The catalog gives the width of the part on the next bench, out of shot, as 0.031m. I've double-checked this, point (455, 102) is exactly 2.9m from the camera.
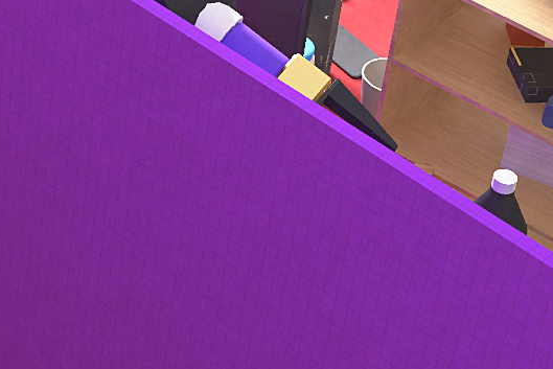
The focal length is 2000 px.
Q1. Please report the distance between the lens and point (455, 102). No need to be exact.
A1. 2.9m

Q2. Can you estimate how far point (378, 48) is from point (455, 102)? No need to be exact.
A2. around 0.4m

